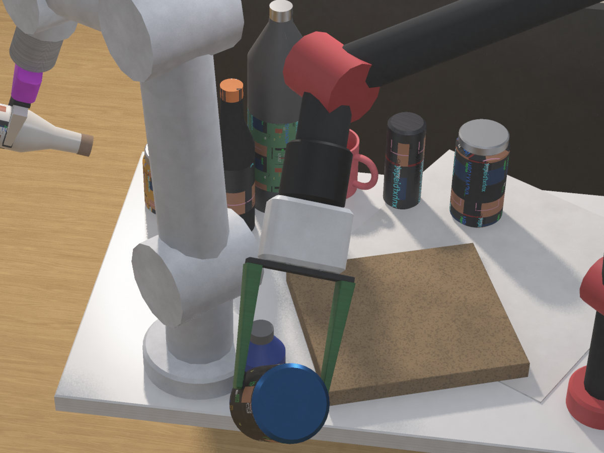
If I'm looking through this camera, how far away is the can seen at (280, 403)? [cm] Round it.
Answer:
about 151cm
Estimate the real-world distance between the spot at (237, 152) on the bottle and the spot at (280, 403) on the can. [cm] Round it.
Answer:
about 70cm
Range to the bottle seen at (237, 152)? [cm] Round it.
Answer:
about 215cm
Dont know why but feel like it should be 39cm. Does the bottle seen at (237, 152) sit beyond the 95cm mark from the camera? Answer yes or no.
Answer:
yes
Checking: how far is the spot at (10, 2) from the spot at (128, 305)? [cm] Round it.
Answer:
about 41cm
